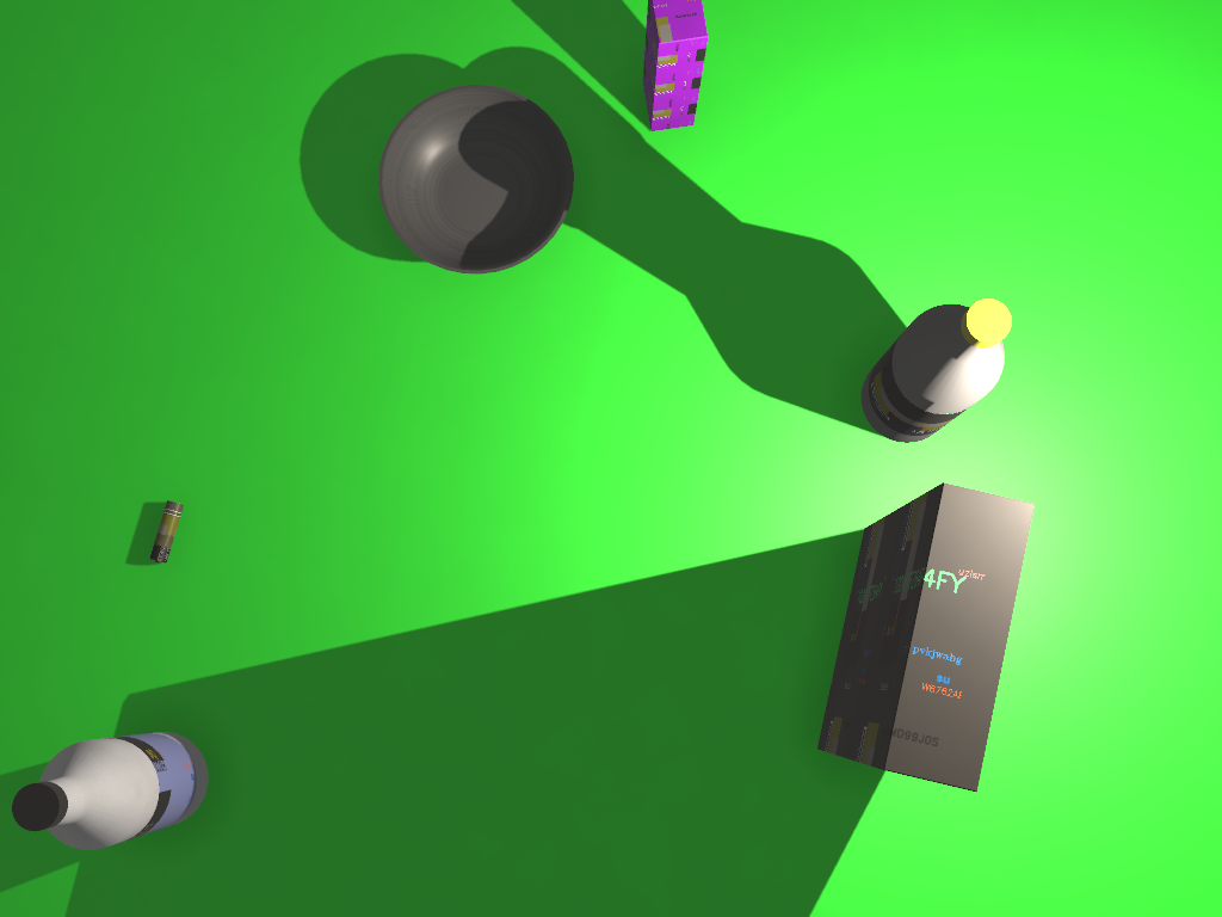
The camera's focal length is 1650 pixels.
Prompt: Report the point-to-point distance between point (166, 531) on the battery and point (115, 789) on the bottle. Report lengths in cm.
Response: ~28.1 centimeters

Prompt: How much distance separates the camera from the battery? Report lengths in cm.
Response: ~135.6 centimeters

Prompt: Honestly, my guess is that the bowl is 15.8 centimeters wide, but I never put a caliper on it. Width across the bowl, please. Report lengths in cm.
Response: ~16.1 centimeters

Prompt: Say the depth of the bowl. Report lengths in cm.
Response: ~140.8 centimeters

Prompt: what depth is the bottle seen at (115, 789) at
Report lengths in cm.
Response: ~113.1 centimeters

